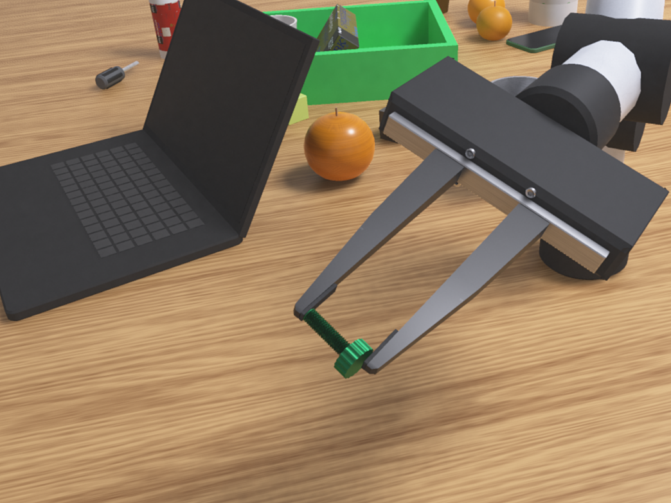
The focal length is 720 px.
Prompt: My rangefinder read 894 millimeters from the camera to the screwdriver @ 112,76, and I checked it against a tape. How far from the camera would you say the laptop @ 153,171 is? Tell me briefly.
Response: Seen from the camera, the laptop @ 153,171 lies at a depth of 670 millimeters.

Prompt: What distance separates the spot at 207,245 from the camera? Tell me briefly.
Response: The camera sees the spot at 207,245 at a depth of 555 millimeters.

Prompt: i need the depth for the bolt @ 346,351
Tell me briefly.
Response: The bolt @ 346,351 has a depth from the camera of 187 millimeters.

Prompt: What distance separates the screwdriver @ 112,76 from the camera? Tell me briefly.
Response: Measured from the camera, the screwdriver @ 112,76 is 894 millimeters away.

